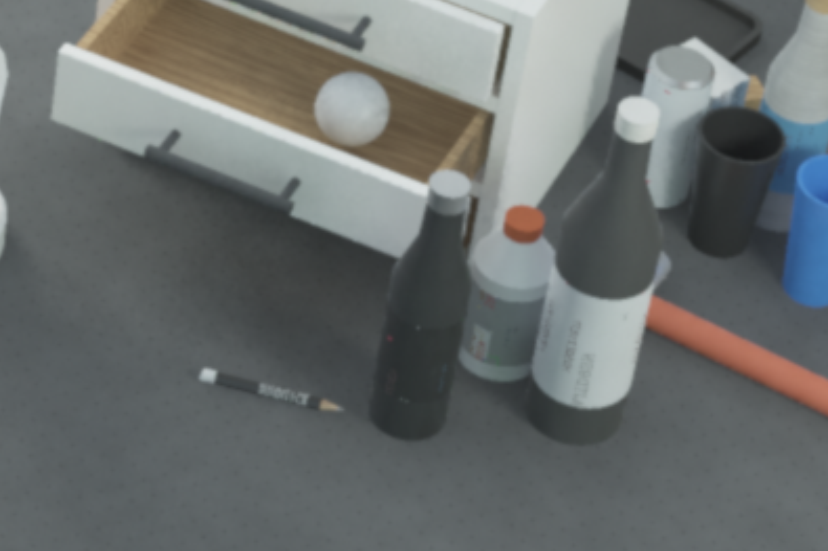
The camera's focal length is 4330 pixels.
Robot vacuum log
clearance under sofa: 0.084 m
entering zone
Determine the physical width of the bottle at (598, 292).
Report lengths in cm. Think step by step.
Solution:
Depth: about 318.5 cm
Opposite edges: (553, 260), (652, 281)
Span in pixels = sqrt((652 - 553)^2 + (281 - 260)^2) = 101 px
Physical span = depth * span in pixels / focal length = 318.5 * 101 / 4330 = 7.4 cm
